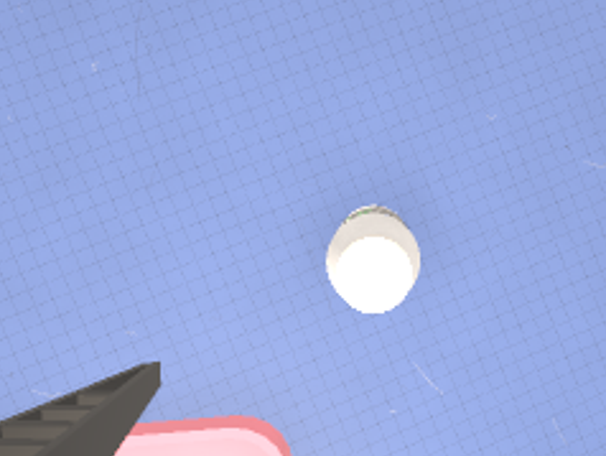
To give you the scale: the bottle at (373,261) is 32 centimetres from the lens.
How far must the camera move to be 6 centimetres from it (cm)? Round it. 26 centimetres
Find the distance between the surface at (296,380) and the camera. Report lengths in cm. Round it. 51 centimetres
